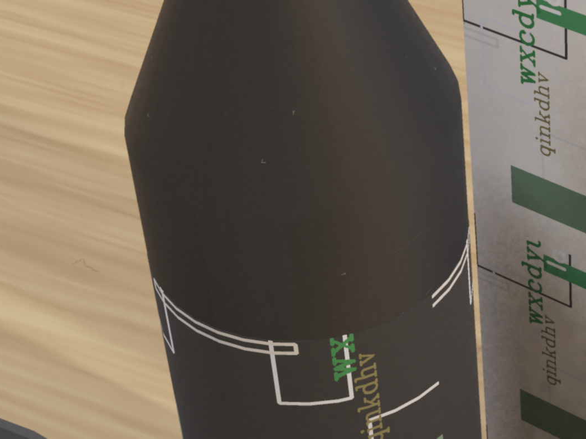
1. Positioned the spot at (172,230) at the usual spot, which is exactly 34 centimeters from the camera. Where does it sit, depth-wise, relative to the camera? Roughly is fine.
34 centimeters
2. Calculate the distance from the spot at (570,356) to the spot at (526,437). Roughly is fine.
3 centimeters
